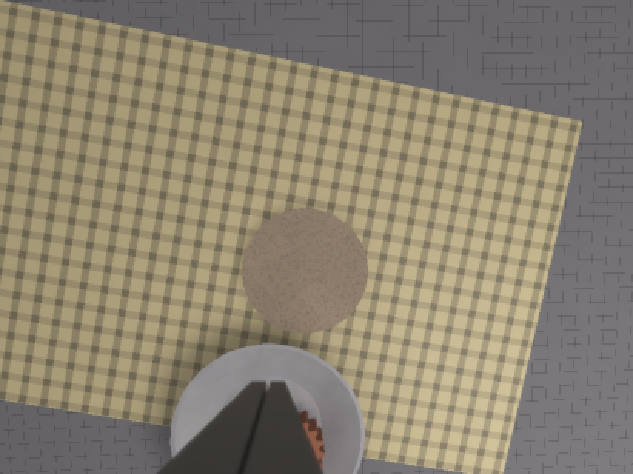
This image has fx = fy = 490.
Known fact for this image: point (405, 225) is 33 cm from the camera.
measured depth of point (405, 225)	33 cm
